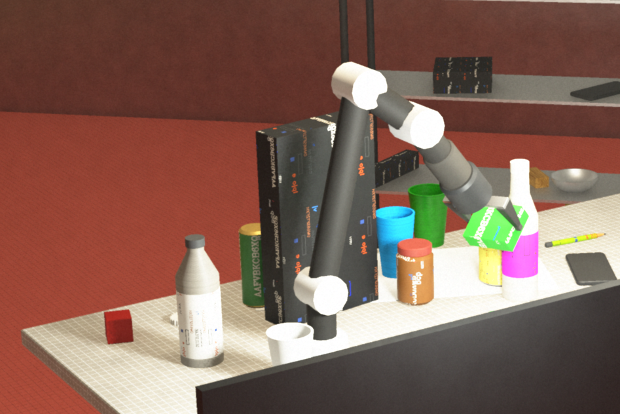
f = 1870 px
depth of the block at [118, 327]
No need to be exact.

3m

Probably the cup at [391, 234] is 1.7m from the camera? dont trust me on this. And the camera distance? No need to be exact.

3.2m

